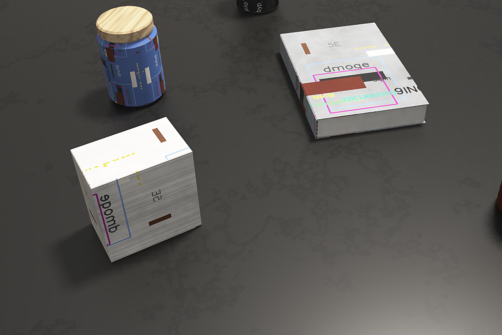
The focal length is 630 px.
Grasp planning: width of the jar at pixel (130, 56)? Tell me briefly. 7cm, roughly.
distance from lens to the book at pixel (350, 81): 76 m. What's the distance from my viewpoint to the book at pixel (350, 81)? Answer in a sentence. That 76 m doesn't fit this picture. I'd estimate 76cm.
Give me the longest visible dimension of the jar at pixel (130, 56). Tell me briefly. Maybe 12cm.
